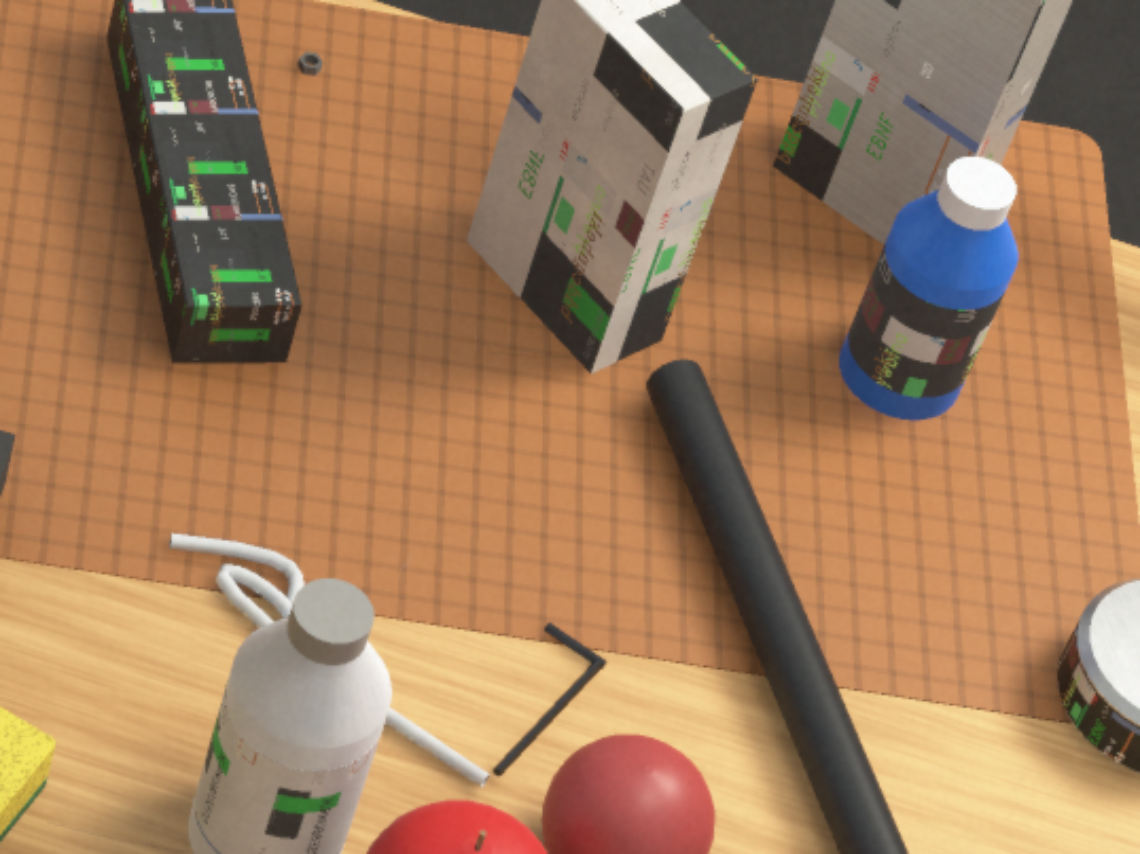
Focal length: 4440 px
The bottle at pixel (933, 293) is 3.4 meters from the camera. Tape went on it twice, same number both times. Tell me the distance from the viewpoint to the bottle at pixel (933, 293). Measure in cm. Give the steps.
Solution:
Distance from the camera = 340.0 cm (from the question)
No estimate is needed, so the answer is 340.0 cm.
